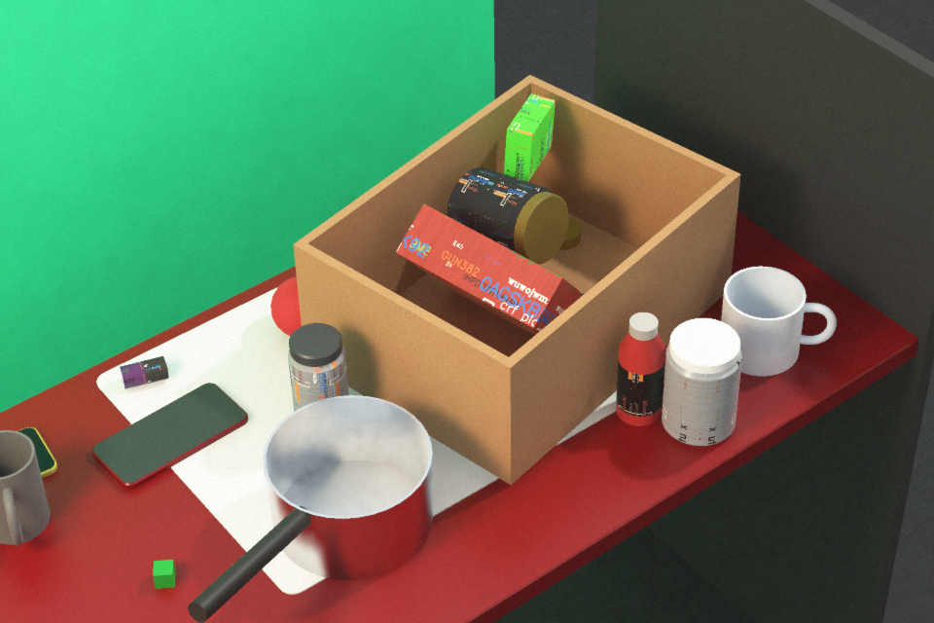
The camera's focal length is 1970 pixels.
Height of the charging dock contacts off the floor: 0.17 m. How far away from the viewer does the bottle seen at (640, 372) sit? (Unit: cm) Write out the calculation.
Actual size ≈ 4.8 cm
Edge pixels: (618, 368), (664, 370)
Size in the image = √((664 - 618)² + (370 - 368)²) = 46 px
Distance from the camera = focal length × actual size / size in the image = 1970 × 4.8 / 46 = 205.6 cm
